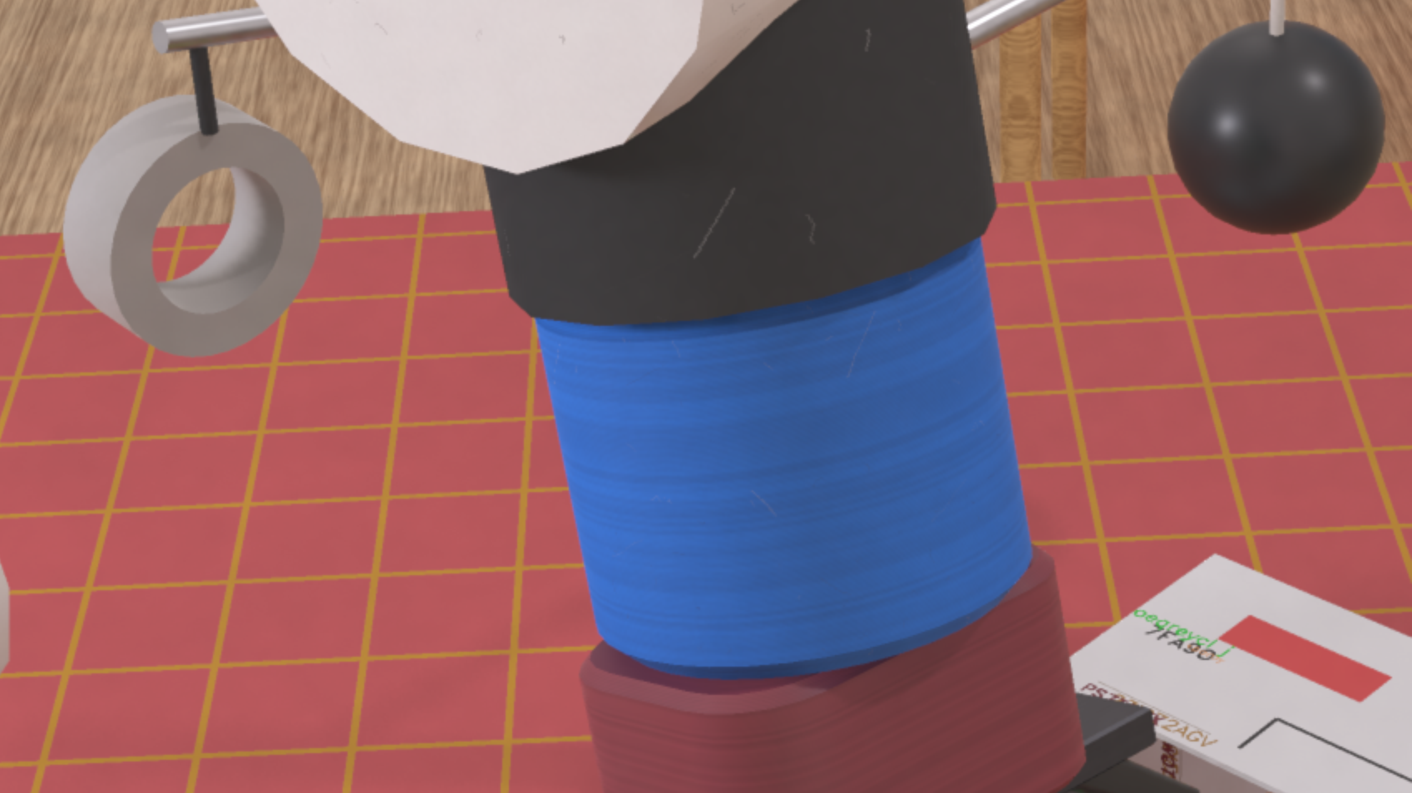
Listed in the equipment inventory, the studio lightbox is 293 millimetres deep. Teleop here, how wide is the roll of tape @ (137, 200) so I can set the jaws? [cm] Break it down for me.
Depth ≈ 69.7 cm
Endpoints: (88, 154), (297, 293)
Size in the image = √((297 - 88)² + (293 - 154)²) = 251 px
Focal length ≈ 3370 px
True size = depth · size in the image / focal length = 69.7 · 251 / 3370 = 5.2 cm
